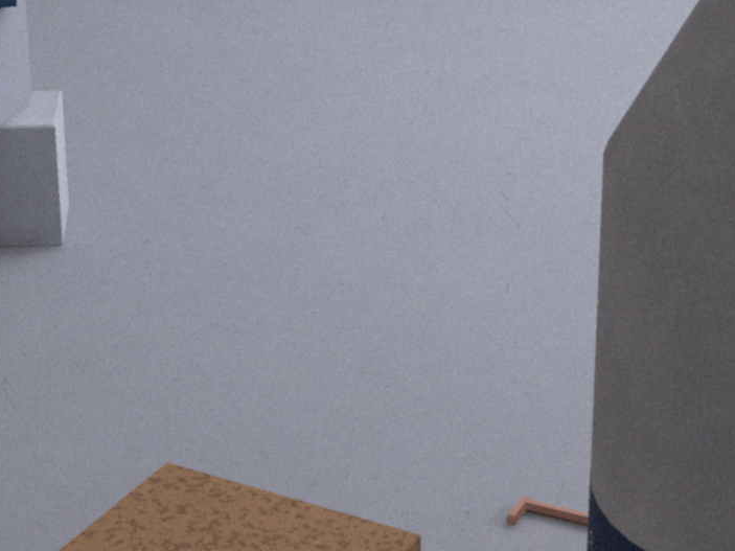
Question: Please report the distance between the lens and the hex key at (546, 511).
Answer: 808 mm.

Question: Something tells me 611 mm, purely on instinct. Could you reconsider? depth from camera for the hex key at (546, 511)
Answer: 808 mm.

